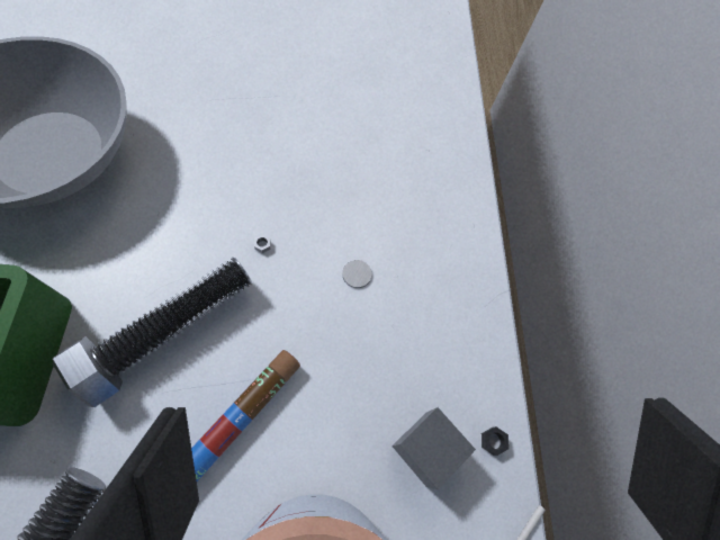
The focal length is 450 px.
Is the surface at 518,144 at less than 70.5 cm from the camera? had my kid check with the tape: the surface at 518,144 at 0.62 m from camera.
Yep
